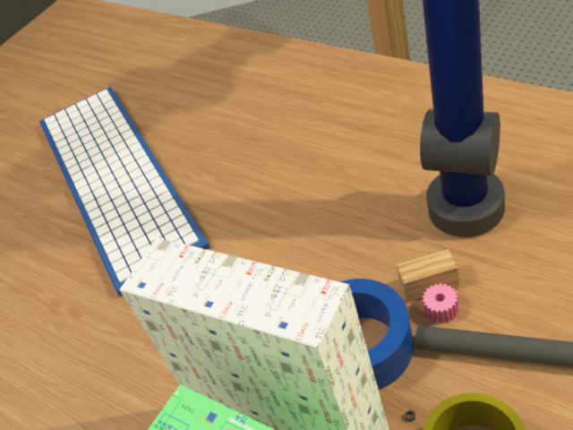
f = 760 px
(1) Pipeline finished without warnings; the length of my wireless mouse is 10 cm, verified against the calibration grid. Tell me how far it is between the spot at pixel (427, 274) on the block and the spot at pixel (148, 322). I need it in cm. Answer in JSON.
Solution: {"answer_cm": 33.4}
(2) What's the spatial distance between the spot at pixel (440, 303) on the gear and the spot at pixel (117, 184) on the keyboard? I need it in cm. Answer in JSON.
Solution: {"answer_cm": 51}
